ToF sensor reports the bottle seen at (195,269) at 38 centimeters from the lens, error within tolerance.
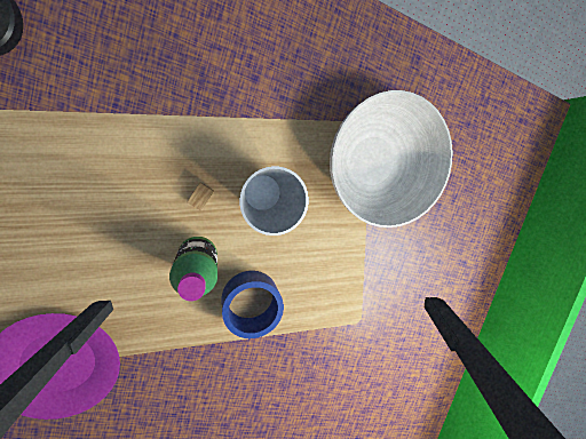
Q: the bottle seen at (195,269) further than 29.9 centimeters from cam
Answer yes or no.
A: Yes
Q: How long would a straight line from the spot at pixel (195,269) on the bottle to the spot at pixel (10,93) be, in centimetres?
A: 33.3 centimeters
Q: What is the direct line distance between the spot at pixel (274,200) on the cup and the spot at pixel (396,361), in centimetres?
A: 43.5 centimeters
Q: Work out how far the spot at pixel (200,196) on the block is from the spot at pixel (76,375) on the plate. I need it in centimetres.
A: 34.7 centimeters
